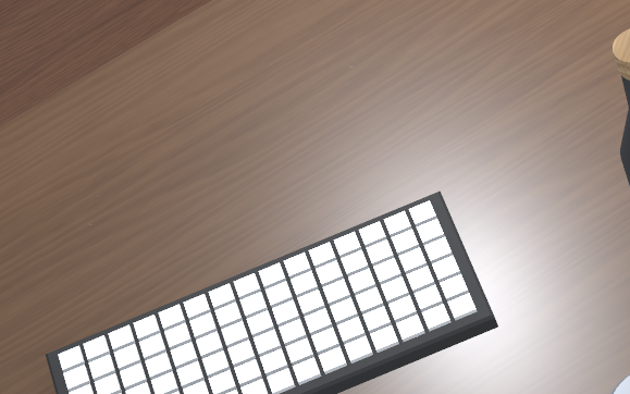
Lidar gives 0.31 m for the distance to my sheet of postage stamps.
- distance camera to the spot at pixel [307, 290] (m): 2
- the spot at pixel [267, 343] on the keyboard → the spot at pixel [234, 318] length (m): 0.04
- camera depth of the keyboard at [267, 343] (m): 1.97
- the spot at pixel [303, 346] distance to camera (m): 1.96
